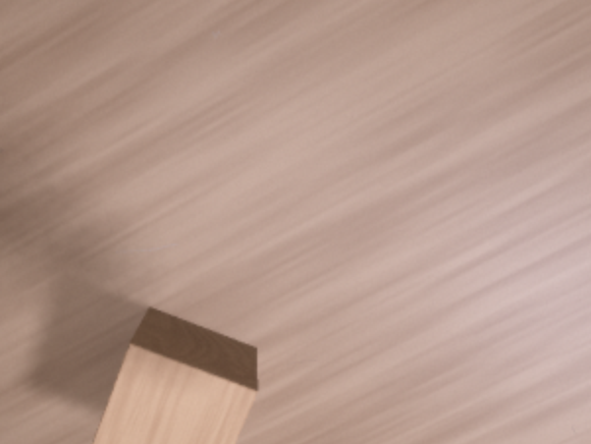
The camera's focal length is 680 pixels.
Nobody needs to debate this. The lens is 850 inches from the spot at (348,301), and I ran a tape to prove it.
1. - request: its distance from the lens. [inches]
That 850 inches doesn't fit this picture. I'd estimate 9.2 inches.
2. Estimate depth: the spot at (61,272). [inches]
It's 8.9 inches away.
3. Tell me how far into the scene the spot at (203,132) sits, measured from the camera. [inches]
Roughly 8.8 inches.
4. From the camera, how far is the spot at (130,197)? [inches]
Somewhere near 8.8 inches.
